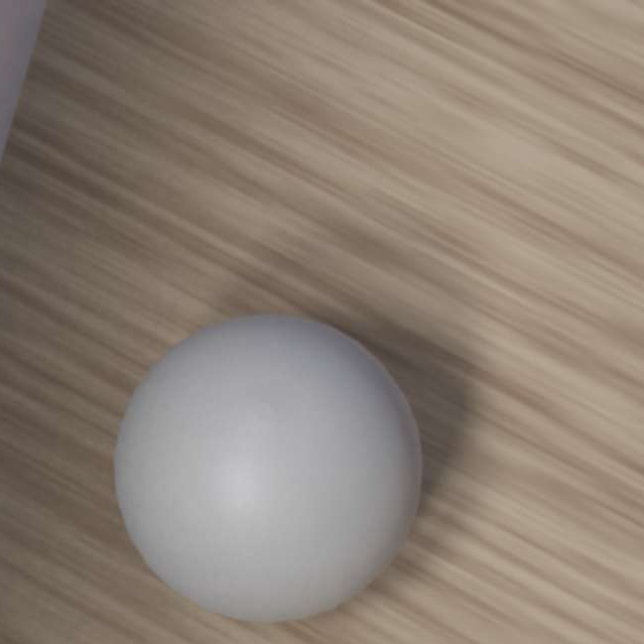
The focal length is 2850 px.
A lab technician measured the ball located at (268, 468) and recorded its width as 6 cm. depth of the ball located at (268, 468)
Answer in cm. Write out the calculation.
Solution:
Actual size ≈ 6.0 cm (as stated)
Endpoints: (159, 359), (376, 575)
Size in the image = √((376 - 159)² + (575 - 359)²) = 306 px
Depth = focal length · actual size / size in the image = 2850 · 6.0 / 306 = 55.9 cm
